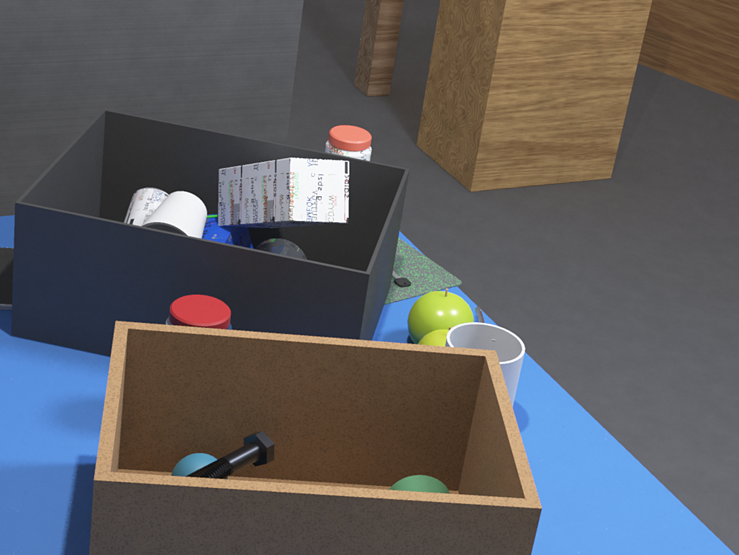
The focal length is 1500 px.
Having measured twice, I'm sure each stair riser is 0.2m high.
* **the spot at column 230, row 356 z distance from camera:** 1.48m
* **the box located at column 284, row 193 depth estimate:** 1.68m
